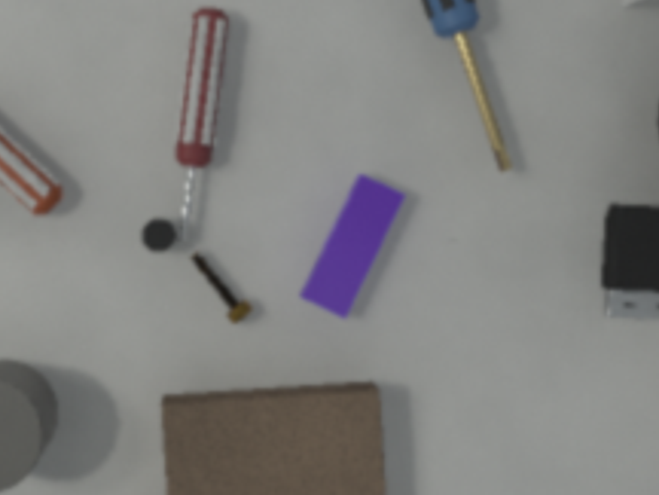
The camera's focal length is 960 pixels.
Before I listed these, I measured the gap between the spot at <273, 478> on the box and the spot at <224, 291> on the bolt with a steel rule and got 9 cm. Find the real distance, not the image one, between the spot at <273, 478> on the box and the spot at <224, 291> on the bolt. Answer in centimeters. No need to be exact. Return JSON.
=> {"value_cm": 9}
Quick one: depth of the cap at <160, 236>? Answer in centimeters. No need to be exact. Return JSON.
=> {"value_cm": 45}
